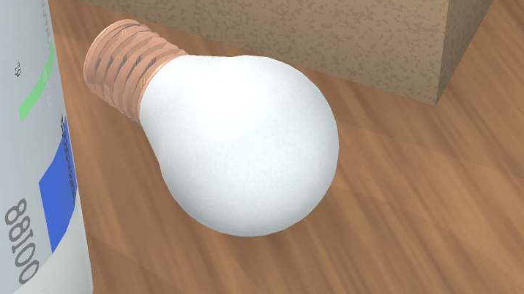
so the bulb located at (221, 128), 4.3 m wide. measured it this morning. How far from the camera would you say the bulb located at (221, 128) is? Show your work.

4.3 m can't be right, so I'll go by the picture.
Physical span ≈ 4.3 cm
Edge pixels: (184, 209), (226, 57)
Span in the image = √((226 − 184)² + (209 − 57)²) = 158 px
Focal length ≈ 1190 px
Distance from the camera = focal length × physical span ÷ span in the image = 1190 × 4.3 ÷ 158 = 32.4 cm
